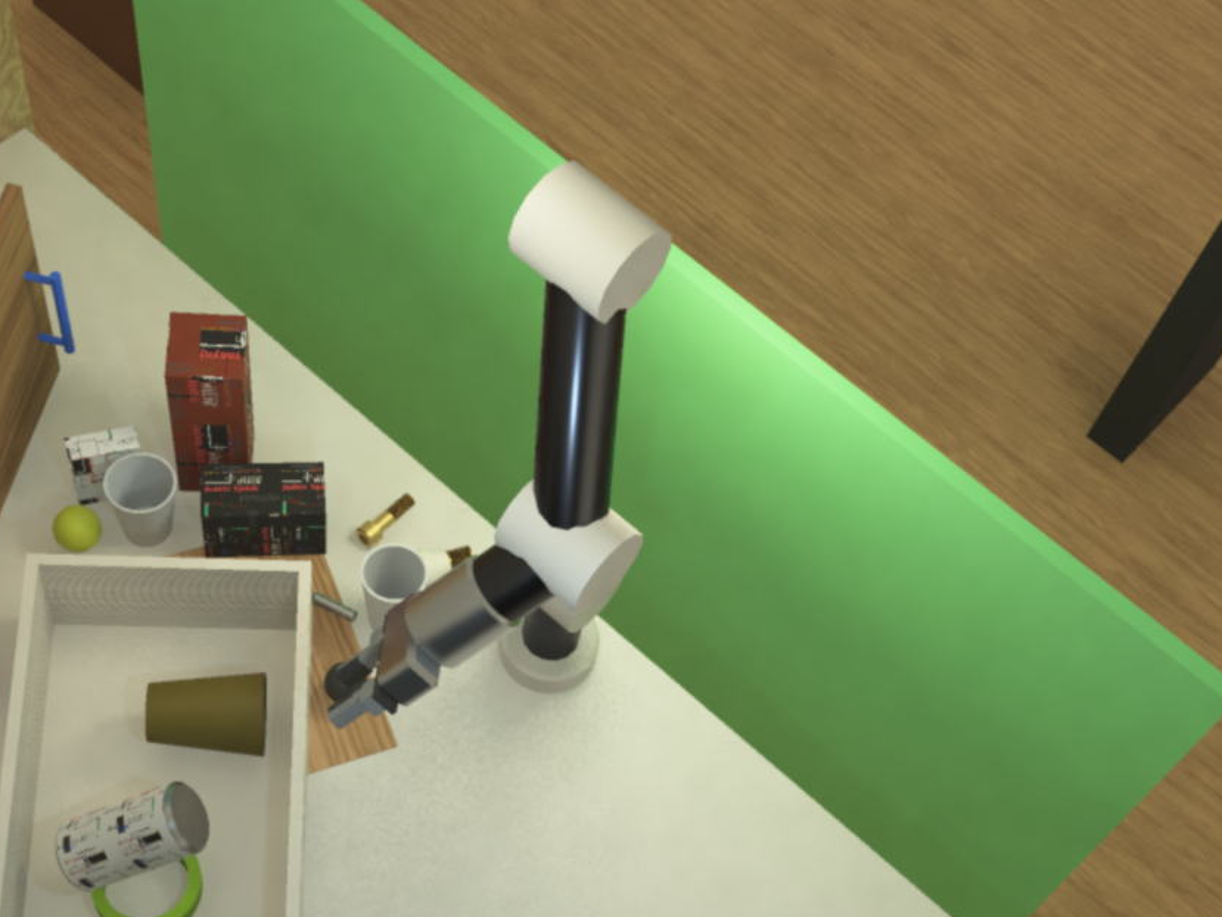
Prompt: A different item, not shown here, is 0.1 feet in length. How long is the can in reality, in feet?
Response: 0.4 feet.

